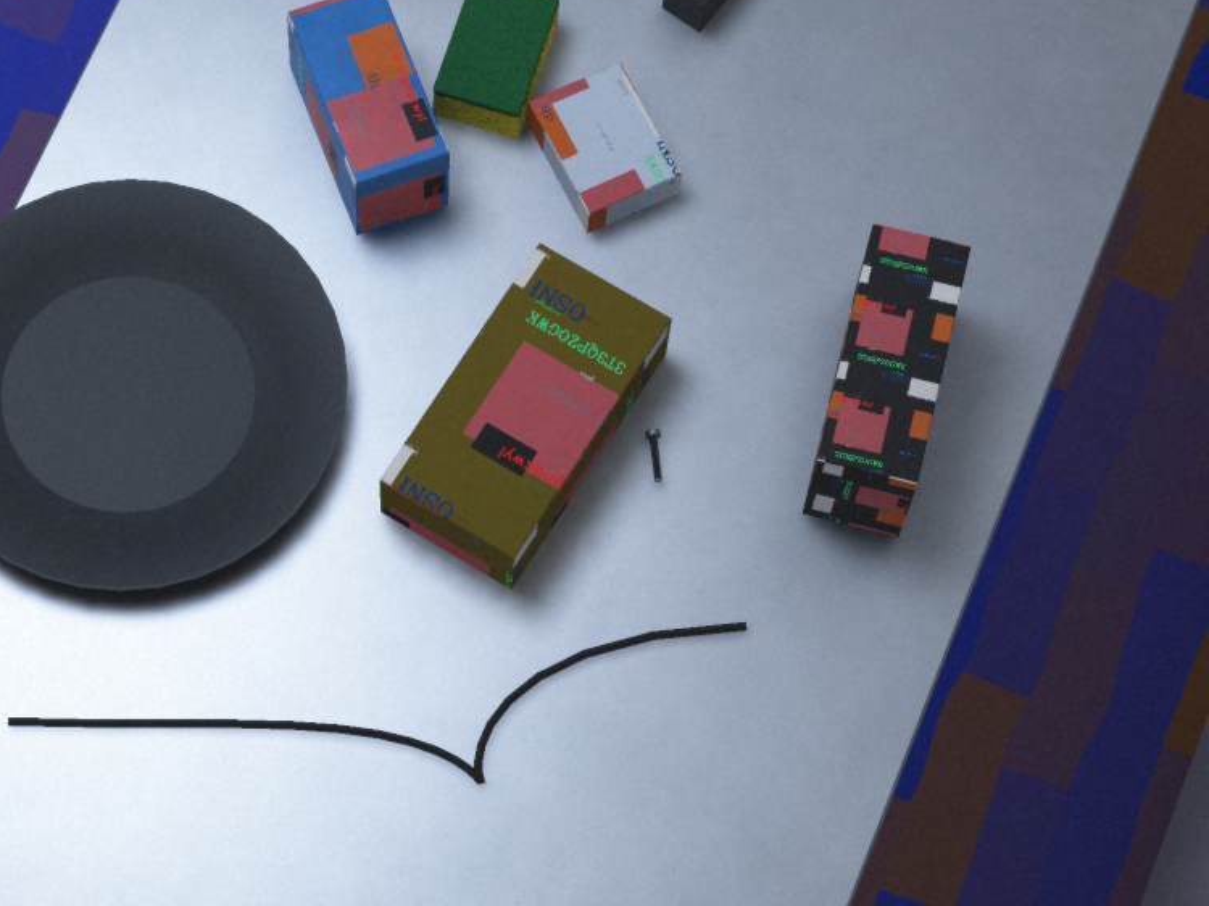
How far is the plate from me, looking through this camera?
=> roughly 2.36 m
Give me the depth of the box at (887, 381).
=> roughly 2.27 m
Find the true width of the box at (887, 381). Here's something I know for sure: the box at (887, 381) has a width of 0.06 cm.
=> I think there's been a mix-up: it looks like 0.06 m, not 0.06 cm.
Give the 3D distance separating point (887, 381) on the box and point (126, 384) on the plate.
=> roughly 0.46 m
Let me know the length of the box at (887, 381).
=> roughly 0.17 m
